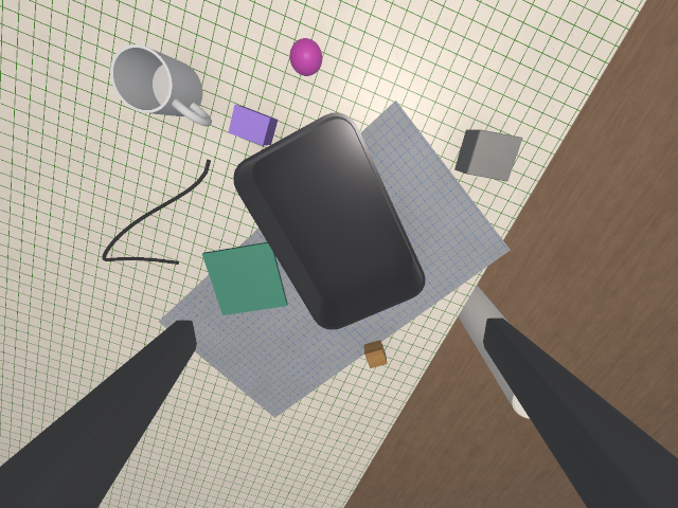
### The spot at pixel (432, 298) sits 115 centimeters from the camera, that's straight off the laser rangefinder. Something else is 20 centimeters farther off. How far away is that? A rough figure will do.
135 centimeters

